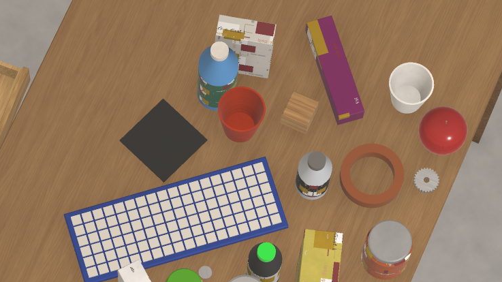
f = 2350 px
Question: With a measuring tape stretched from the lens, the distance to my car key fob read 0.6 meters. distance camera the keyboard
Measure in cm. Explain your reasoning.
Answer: True size ≈ 13.2 cm
Edges: (165, 184), (186, 257)
Apparent size = √((186 − 165)² + (257 − 184)²) = 76 px
Distance from the camera = focal length × true size ÷ apparent size = 2350 × 13.2 ÷ 76 = 408.2 cm
